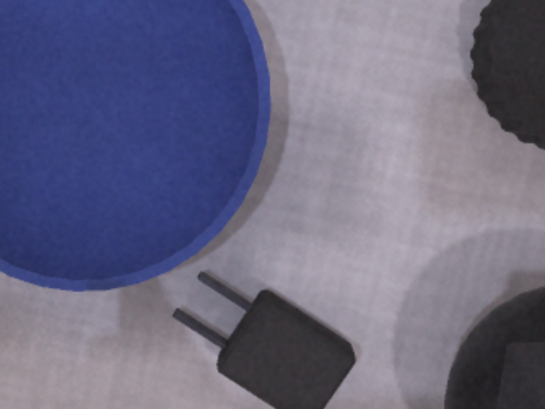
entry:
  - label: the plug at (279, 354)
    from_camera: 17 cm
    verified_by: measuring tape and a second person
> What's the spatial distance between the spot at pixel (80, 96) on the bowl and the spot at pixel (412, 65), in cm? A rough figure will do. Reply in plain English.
It comes to 7 cm.
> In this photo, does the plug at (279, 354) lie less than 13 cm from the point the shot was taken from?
No.
